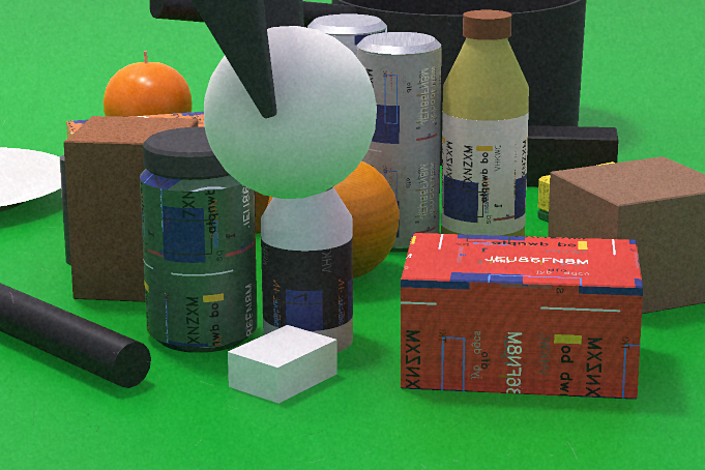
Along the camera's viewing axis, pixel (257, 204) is 108.8 centimetres out.
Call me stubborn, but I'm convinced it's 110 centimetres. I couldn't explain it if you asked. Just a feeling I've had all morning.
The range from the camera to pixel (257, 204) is 108.8 centimetres.
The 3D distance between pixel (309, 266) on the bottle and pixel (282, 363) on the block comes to 6.6 centimetres.
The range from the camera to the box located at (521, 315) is 83.1 centimetres.
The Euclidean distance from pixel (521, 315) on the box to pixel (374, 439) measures 10.1 centimetres.
